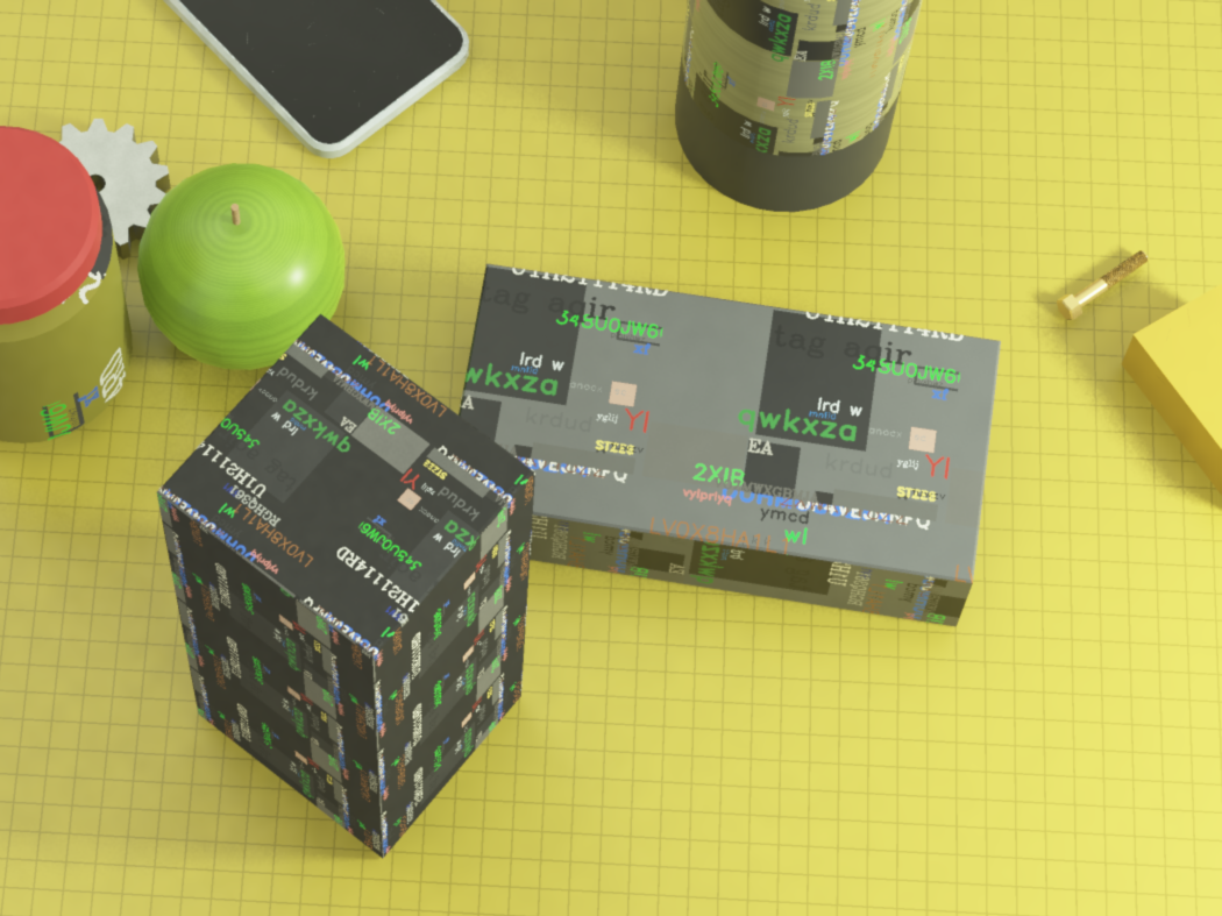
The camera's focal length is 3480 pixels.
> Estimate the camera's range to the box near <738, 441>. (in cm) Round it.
~113 centimetres.
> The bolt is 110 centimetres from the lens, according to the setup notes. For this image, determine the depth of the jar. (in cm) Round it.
~100 centimetres.
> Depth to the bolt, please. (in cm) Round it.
110 centimetres.
